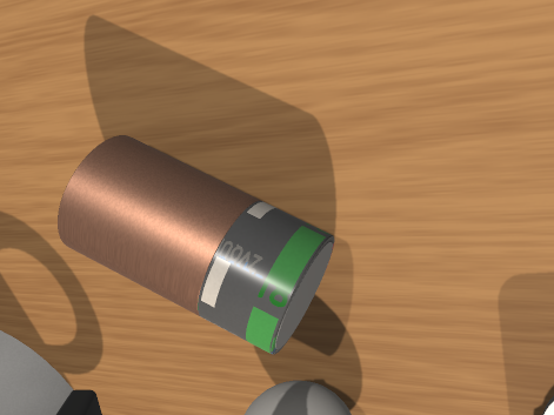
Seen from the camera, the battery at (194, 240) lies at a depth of 14.7cm.
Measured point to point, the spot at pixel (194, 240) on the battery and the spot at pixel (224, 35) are 4.9cm apart.
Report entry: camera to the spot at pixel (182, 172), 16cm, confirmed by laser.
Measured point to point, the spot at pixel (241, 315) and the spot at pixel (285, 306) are 1.2cm apart.
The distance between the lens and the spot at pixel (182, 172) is 16cm.
